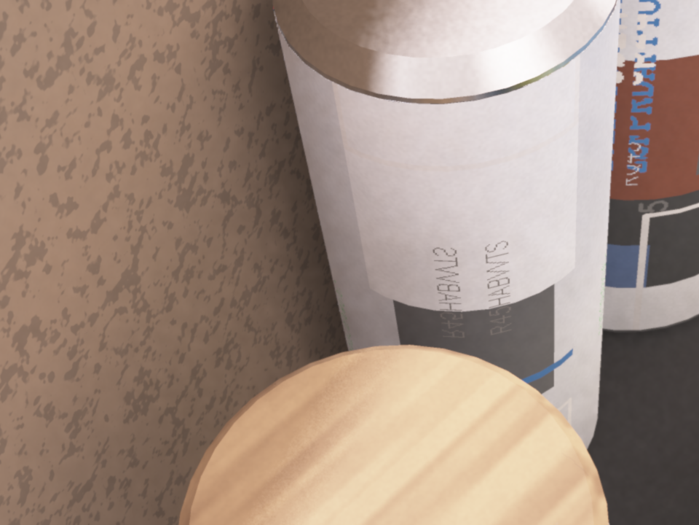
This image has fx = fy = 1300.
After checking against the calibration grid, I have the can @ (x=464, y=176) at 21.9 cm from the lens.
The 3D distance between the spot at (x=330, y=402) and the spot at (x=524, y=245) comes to 5.4 cm.
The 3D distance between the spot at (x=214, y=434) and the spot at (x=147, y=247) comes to 6.3 cm.
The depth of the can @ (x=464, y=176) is 21.9 cm.
